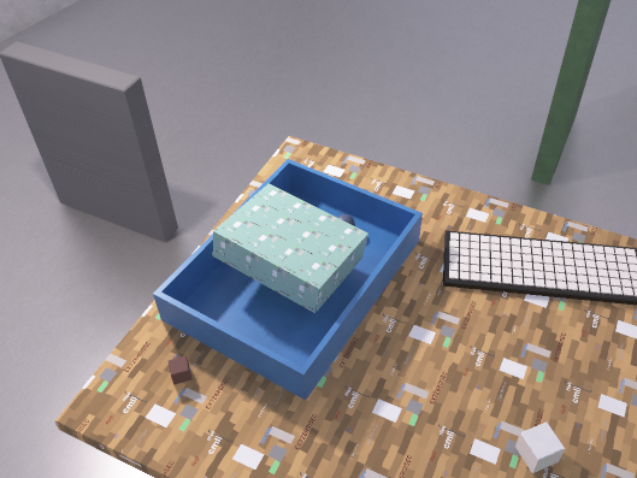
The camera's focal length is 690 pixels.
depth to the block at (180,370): 110 centimeters
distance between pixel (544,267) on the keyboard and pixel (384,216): 30.8 centimeters
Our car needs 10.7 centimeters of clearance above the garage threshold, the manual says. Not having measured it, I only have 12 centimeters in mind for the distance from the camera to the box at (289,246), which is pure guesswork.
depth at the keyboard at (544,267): 124 centimeters
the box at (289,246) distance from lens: 115.7 centimeters
